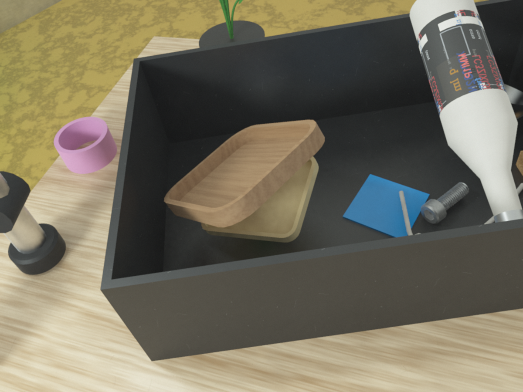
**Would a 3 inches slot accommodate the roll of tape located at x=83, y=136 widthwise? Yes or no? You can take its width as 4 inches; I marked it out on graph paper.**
No

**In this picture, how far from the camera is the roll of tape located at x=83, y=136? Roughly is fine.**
~40 inches

